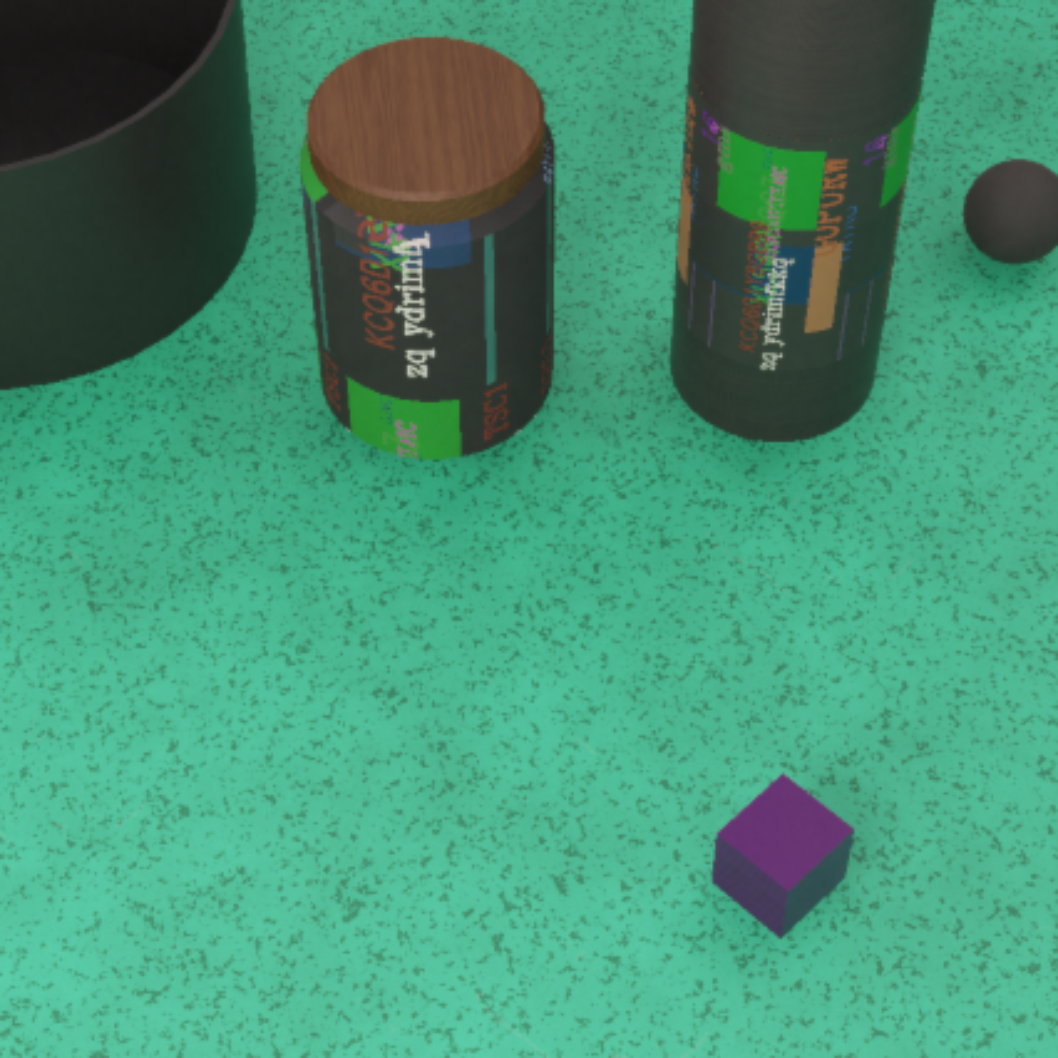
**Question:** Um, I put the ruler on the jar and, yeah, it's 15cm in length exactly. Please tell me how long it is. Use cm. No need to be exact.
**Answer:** 15cm

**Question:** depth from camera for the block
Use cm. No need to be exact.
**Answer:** approx. 77cm

